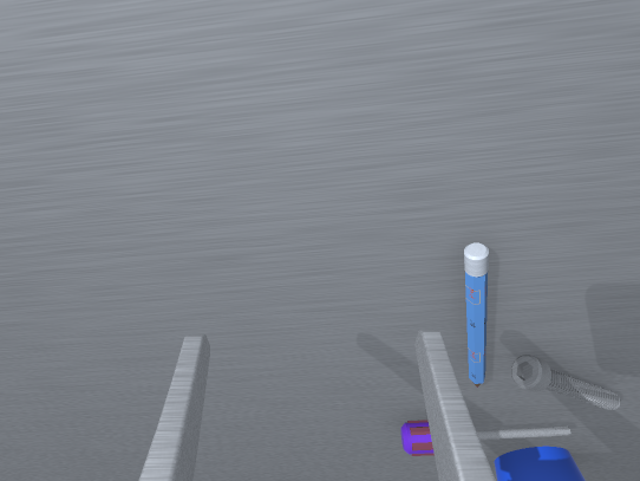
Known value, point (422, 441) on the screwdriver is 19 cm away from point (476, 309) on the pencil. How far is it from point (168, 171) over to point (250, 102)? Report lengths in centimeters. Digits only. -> 5
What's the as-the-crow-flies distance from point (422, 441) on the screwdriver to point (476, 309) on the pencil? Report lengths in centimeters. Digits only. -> 19
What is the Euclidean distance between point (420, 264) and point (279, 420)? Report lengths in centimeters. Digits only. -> 24
